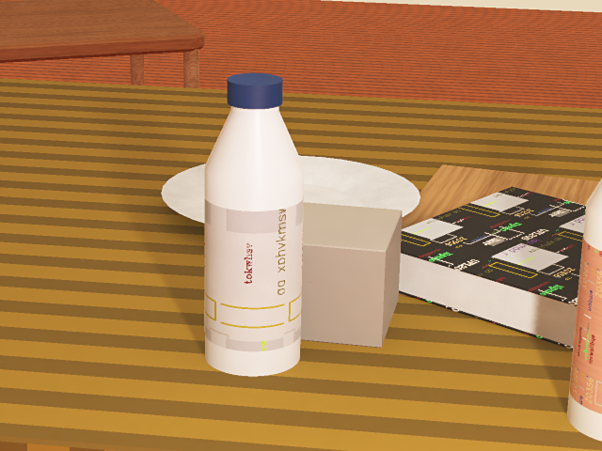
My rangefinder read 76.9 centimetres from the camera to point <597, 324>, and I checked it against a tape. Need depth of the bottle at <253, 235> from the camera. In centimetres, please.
82.6 centimetres

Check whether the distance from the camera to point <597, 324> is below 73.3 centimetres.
No

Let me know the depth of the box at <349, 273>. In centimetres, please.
88.7 centimetres

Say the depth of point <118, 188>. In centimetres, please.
120.6 centimetres

